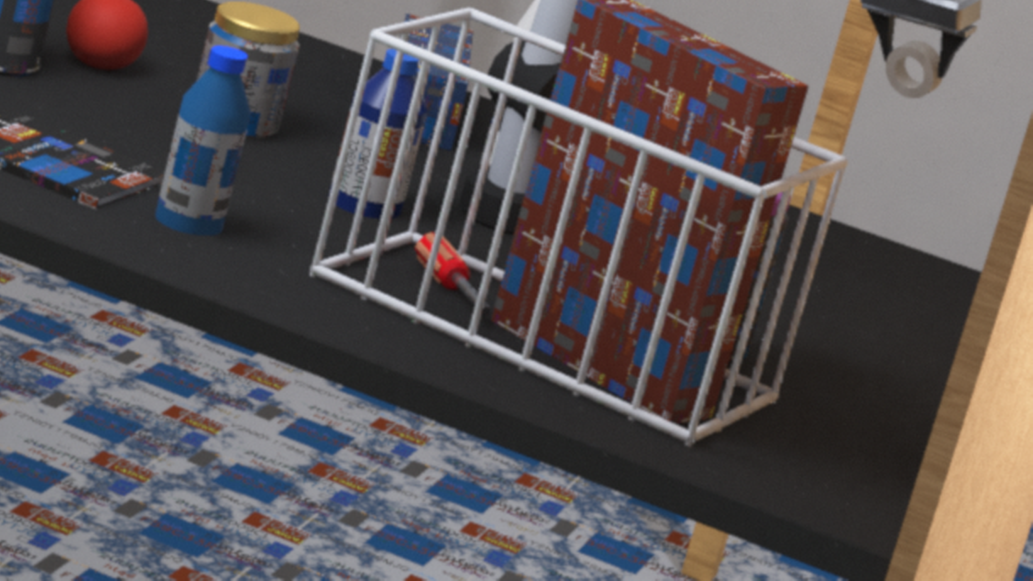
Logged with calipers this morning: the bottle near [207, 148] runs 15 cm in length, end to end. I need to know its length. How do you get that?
Real span = 15.0 cm (as stated)
Answer: 15.0 cm
